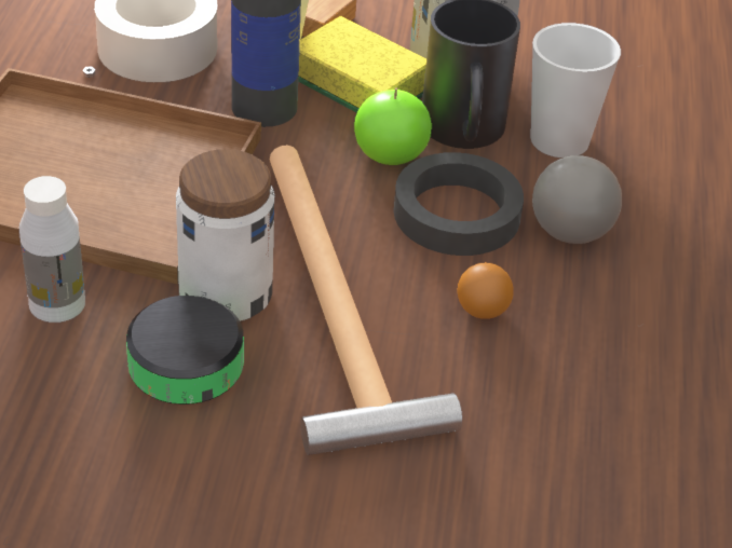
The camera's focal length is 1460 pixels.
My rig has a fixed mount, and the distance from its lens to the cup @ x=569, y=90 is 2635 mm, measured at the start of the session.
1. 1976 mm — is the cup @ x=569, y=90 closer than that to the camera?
no
